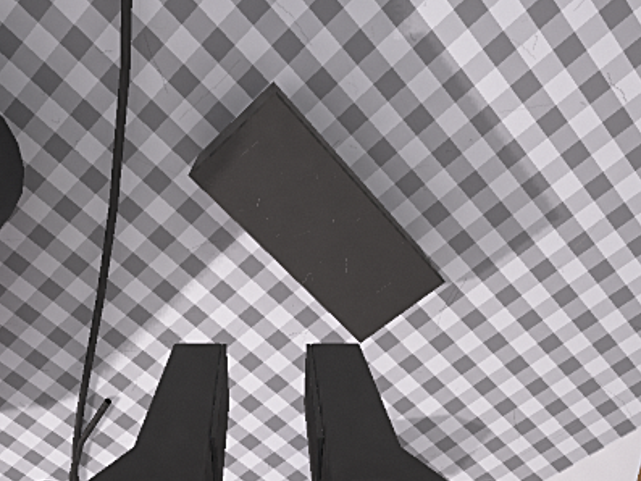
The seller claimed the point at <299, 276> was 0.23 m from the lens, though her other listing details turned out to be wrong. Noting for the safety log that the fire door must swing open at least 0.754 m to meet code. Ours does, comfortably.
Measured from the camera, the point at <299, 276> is 0.178 m away.
